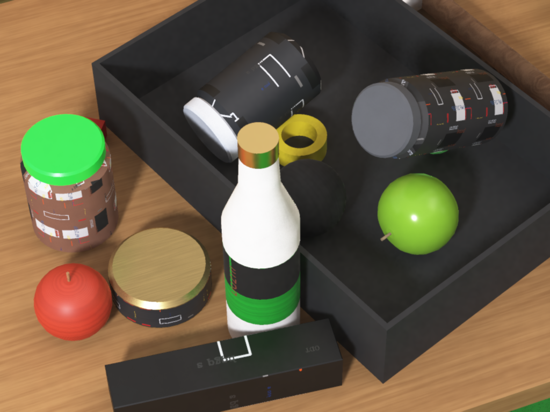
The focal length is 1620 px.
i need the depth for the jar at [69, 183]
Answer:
4.3 feet
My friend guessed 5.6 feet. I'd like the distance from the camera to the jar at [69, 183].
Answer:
4.3 feet
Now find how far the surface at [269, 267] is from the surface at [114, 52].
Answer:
1 foot
